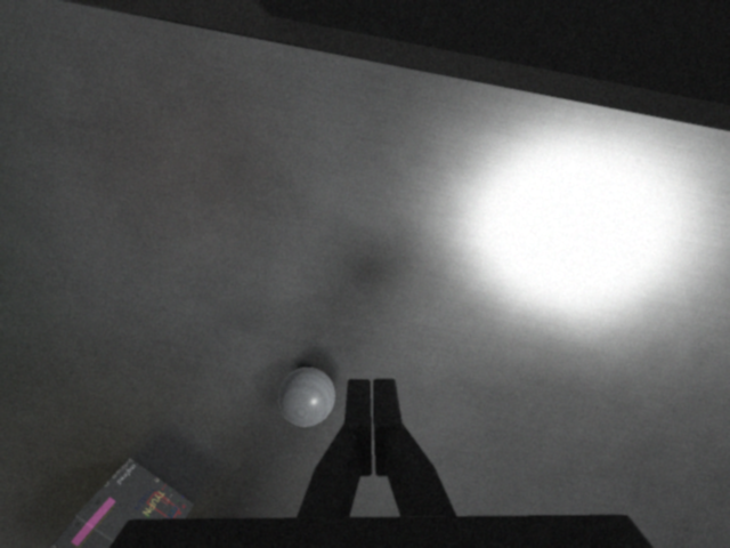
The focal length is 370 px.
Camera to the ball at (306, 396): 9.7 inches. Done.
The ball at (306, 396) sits 9.7 inches from the camera.
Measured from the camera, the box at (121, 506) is 11 inches away.
